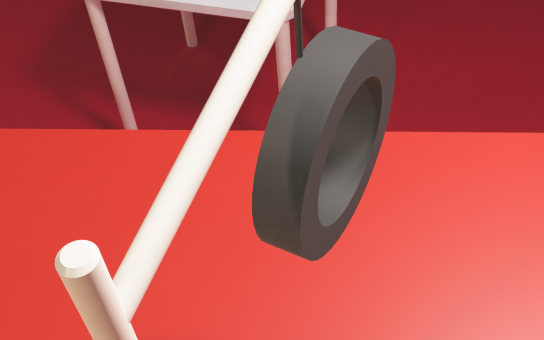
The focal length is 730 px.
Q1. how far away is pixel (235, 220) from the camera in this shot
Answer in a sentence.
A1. The camera is separated from pixel (235, 220) by 61.8 centimeters.

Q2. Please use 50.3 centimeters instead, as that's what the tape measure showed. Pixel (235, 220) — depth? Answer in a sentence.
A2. The distance from the camera to pixel (235, 220) is 50.3 centimeters.

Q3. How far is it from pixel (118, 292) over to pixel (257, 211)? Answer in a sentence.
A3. A straight line from pixel (118, 292) to pixel (257, 211) would be 8.1 centimeters long.

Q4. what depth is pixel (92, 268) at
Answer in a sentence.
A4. The camera is separated from pixel (92, 268) by 16.8 centimeters.

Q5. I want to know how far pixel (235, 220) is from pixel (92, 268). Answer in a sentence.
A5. Pixel (235, 220) and pixel (92, 268) are 33.6 centimeters apart.

